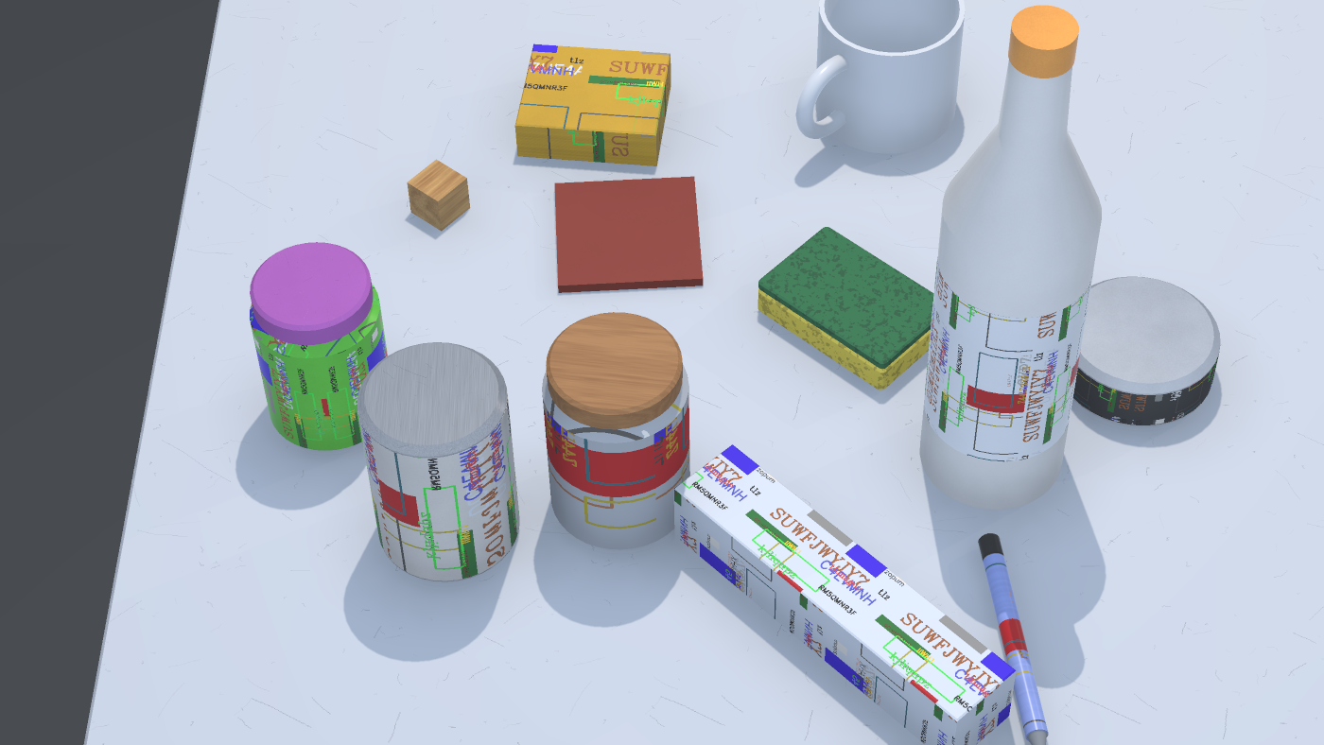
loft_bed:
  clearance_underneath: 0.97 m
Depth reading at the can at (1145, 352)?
Approximately 1.36 m
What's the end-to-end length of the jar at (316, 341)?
Approximately 0.11 m
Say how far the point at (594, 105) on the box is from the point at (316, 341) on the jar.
Approximately 0.28 m
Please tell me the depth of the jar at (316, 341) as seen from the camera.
Approximately 1.3 m
